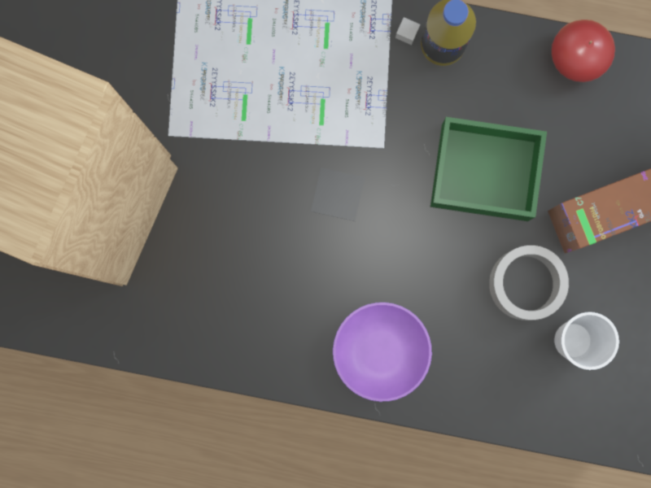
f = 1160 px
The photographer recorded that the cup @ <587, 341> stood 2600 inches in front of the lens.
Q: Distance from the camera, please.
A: About 61.9 inches, going by the photo. Is 2600 inches a typo?
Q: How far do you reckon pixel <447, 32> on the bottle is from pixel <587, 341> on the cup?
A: 18.1 inches
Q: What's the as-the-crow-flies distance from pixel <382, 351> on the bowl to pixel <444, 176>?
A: 10 inches
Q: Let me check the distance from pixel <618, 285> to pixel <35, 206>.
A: 32.7 inches
